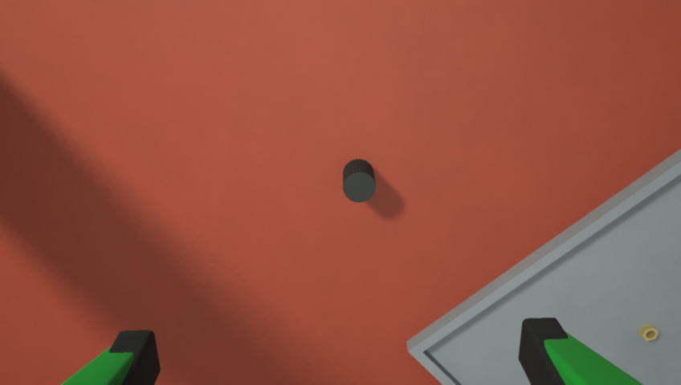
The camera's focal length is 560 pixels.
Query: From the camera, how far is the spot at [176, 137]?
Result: 13.5 in
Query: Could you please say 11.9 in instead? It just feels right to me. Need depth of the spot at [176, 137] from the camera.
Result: 13.5 in
